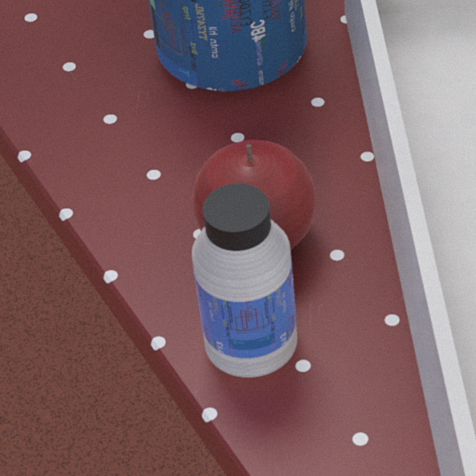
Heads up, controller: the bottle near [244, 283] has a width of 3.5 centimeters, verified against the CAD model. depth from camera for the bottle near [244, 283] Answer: It's 57.6 centimeters away.
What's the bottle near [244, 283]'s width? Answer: 3.5 centimeters wide.
